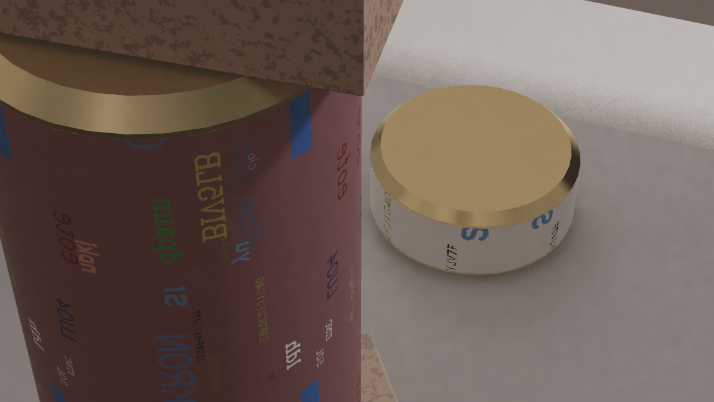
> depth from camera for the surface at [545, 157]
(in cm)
58.6 centimeters
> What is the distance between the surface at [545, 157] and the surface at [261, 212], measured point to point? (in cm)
36.6 centimeters
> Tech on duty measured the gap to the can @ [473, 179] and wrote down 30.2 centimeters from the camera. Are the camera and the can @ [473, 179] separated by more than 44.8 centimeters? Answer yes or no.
no
